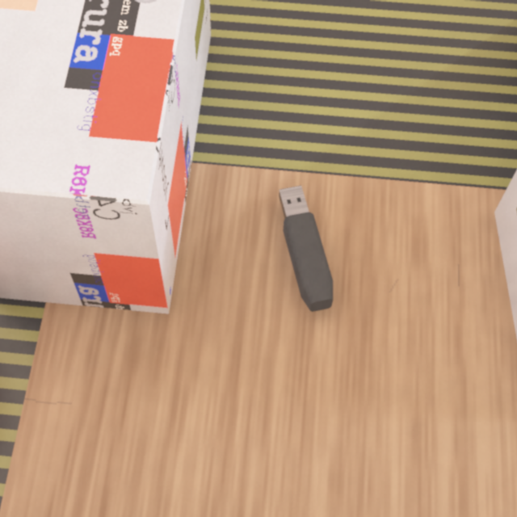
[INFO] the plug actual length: 45mm
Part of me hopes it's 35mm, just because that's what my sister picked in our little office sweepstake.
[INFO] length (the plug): 45mm
